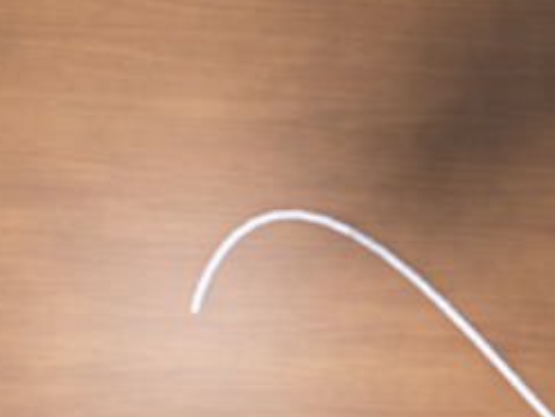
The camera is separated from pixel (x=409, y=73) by 29.6 cm.
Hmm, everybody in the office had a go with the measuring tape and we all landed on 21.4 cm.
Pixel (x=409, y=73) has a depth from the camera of 21.4 cm.
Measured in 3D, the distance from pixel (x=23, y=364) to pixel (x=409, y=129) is 17.2 cm.
